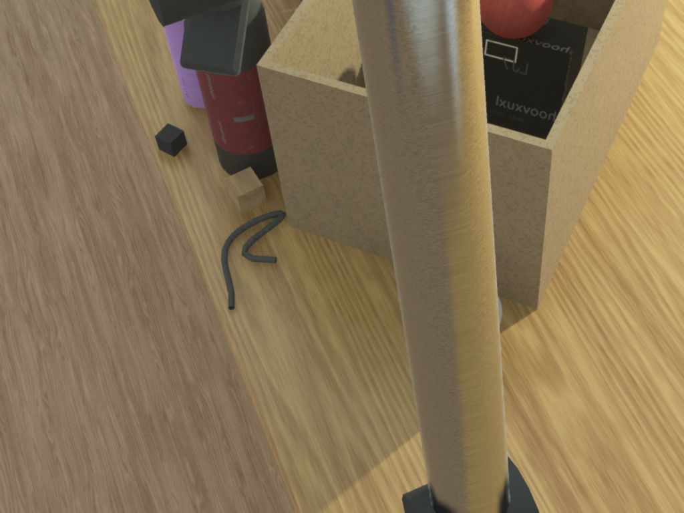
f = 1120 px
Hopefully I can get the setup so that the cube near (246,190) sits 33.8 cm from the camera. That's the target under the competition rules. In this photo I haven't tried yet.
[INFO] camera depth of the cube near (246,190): 111.6 cm.
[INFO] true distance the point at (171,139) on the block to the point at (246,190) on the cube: 11.7 cm.
